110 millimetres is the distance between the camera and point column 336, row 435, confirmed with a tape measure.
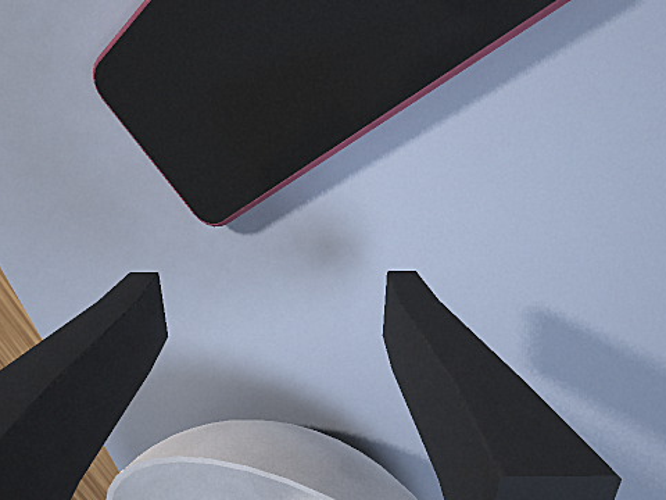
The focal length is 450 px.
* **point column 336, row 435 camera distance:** 110 millimetres
